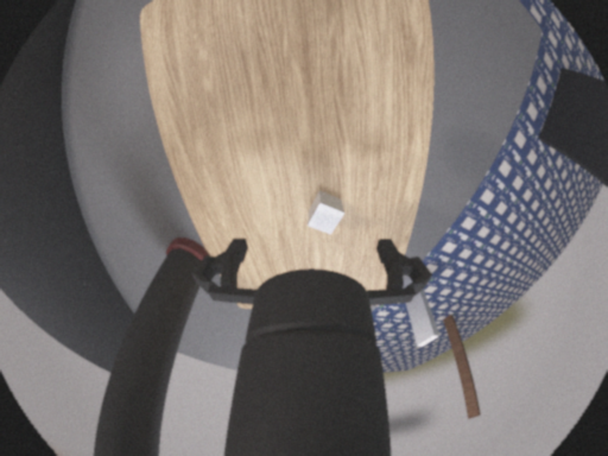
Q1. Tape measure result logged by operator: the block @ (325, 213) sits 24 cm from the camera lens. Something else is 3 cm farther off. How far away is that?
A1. 27 cm

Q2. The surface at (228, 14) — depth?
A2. 12.5 cm

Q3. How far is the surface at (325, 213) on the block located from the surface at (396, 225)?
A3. 11.9 cm

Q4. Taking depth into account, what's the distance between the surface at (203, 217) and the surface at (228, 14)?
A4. 27.5 cm

